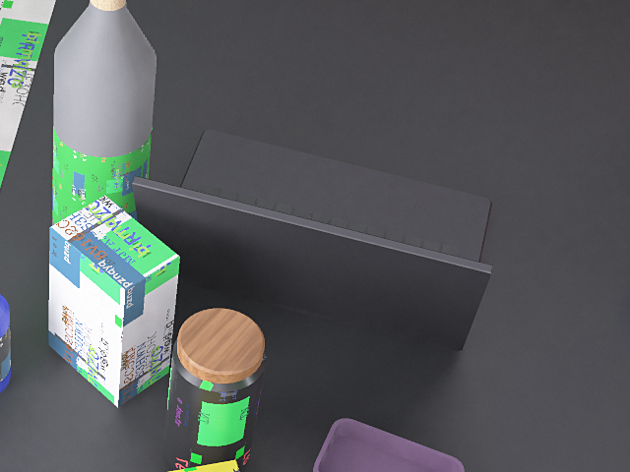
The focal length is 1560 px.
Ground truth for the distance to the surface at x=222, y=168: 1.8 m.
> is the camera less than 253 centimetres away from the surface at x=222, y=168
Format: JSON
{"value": true}
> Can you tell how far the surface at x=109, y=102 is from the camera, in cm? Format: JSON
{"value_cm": 150}
